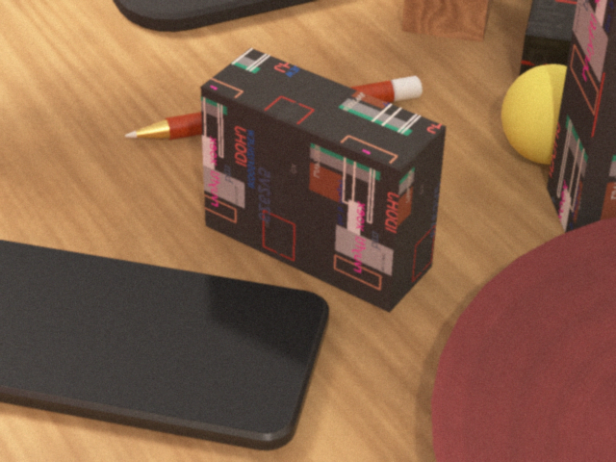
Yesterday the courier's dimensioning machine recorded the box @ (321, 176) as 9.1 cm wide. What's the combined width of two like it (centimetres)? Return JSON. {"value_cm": 18.2}
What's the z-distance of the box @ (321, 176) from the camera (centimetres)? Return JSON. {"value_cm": 50}
